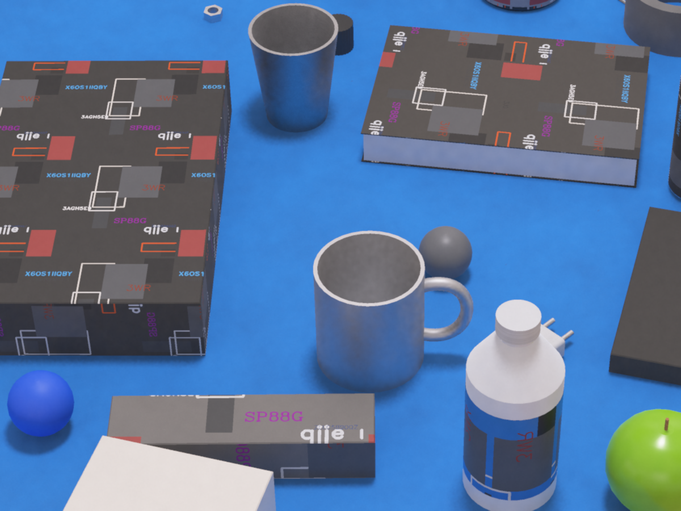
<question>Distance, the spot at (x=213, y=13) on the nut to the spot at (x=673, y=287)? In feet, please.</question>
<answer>1.8 feet</answer>
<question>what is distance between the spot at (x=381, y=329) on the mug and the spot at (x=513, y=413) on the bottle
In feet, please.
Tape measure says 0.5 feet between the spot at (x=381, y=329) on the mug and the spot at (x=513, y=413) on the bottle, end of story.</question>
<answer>0.5 feet</answer>
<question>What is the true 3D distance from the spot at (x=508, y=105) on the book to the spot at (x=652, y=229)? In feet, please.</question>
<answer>0.6 feet</answer>
